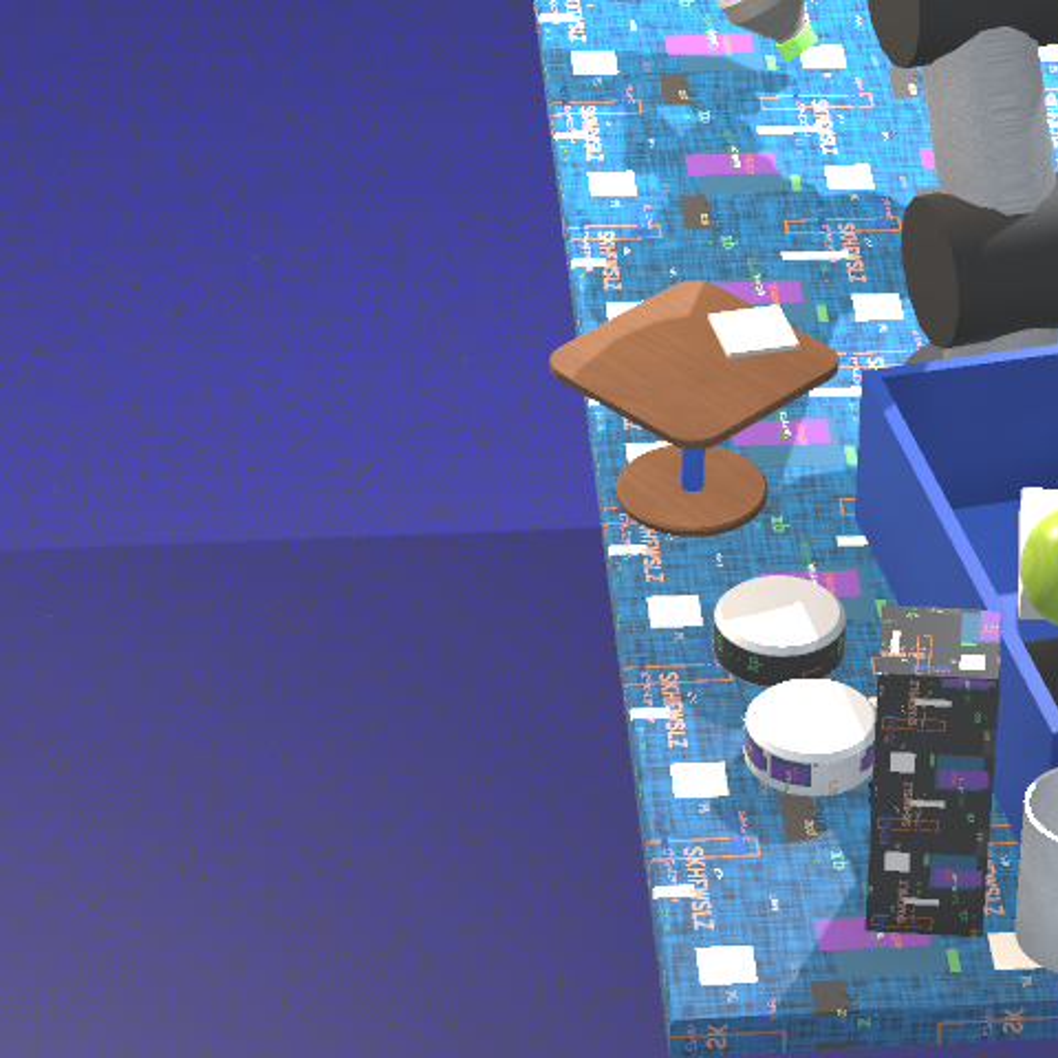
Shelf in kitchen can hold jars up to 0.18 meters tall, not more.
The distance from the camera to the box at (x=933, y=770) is 2.91 meters.
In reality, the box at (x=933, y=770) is 0.07 meters wide.
